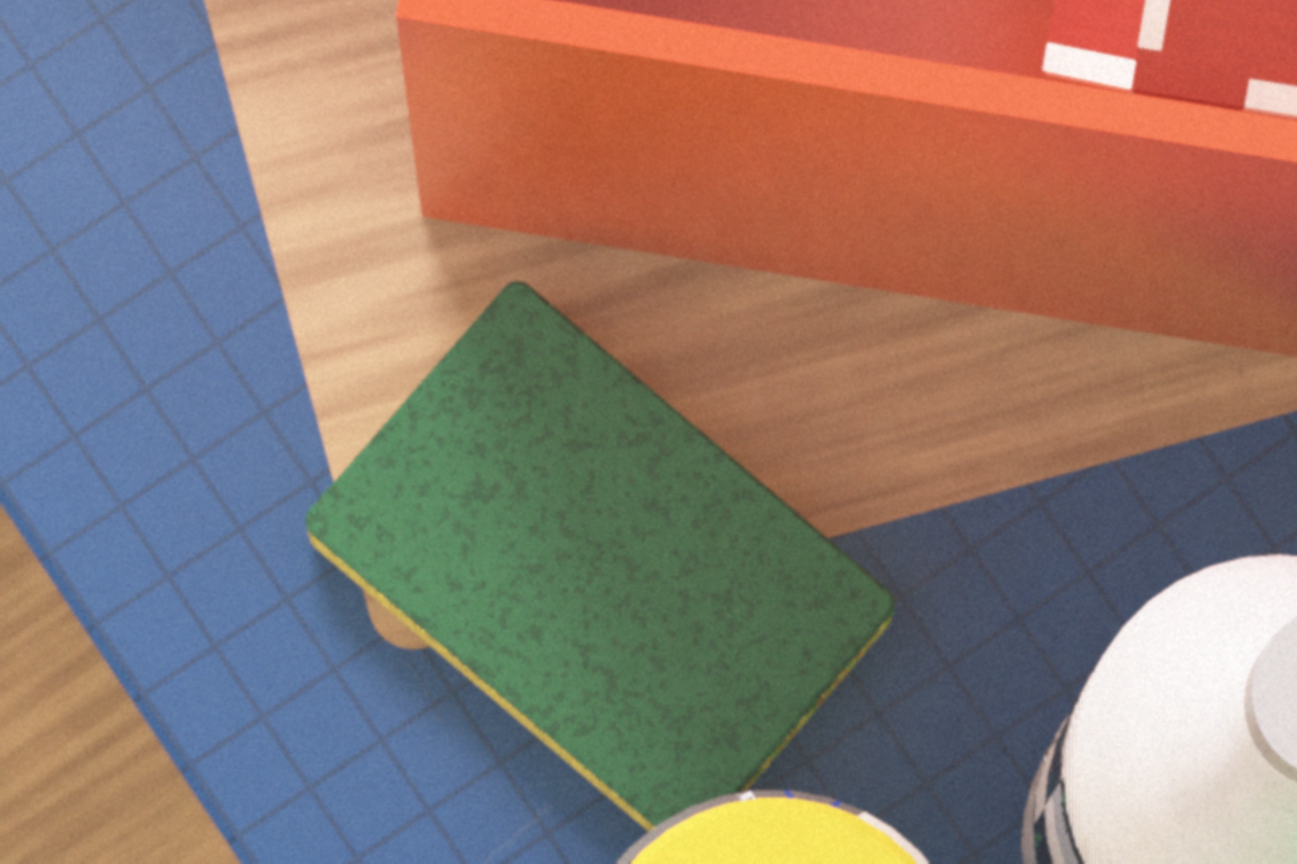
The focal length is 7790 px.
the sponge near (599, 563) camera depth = 1.6 m.
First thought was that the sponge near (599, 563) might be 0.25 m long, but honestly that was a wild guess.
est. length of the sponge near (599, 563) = 0.11 m.
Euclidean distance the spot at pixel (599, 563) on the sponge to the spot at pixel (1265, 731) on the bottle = 0.3 m.
